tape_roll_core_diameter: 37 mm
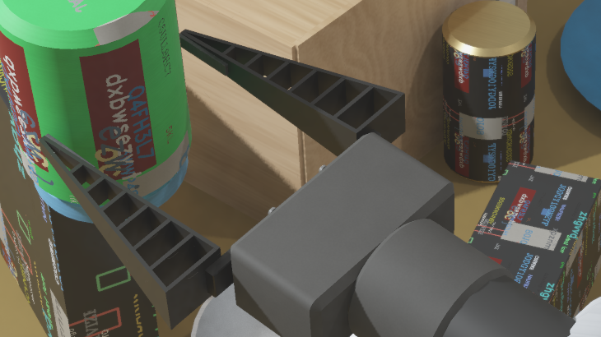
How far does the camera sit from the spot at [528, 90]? 1525 mm
